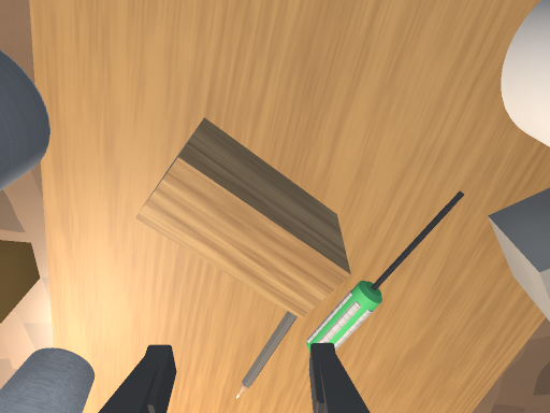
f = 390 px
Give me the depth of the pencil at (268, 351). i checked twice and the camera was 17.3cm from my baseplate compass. I'd say 27cm.
